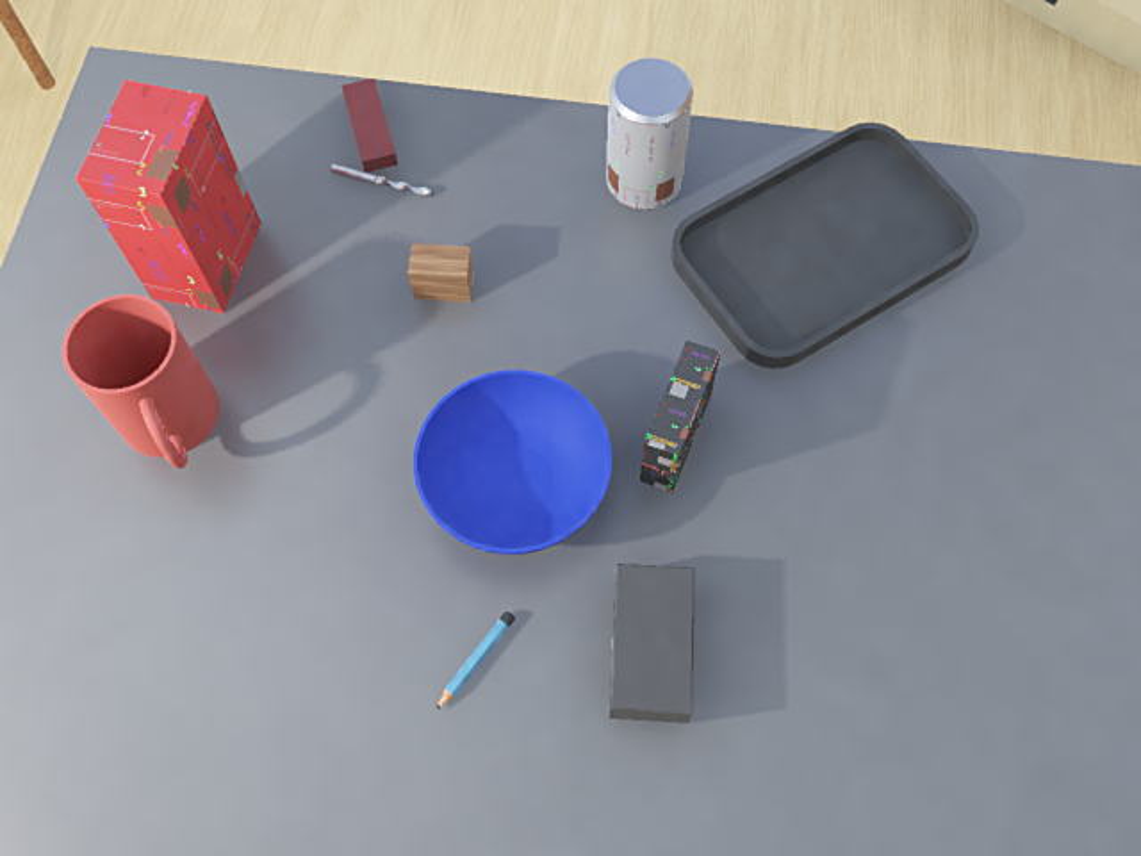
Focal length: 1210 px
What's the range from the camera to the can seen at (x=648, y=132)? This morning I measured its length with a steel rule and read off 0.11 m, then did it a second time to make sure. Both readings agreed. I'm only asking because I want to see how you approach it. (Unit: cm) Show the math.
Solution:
Actual size ≈ 11.0 cm, as given
Edges: (638, 207), (655, 58)
Size in pixels = √((655 - 638)² + (207 - 58)²) = 150 px
Distance from the camera = focal length · actual size / size in pixels = 1210 · 11.0 / 150 = 88.7 cm
